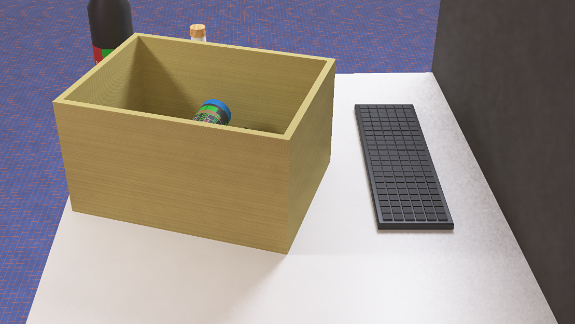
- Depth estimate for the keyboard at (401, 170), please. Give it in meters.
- The scene depth at the keyboard at (401, 170) is 1.4 metres.
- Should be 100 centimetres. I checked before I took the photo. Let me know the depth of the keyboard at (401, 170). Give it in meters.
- Along the camera's viewing axis, the keyboard at (401, 170) is 1 metre out.
